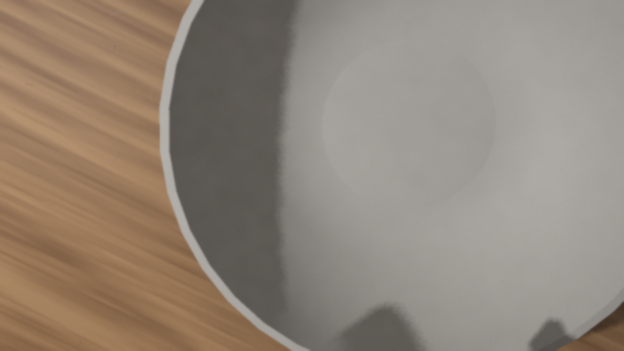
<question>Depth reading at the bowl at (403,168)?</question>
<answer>208 mm</answer>
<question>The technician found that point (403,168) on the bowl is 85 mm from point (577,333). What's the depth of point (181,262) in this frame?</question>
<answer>243 mm</answer>
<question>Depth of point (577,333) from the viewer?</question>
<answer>180 mm</answer>
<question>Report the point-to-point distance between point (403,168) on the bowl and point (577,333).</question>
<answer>85 mm</answer>
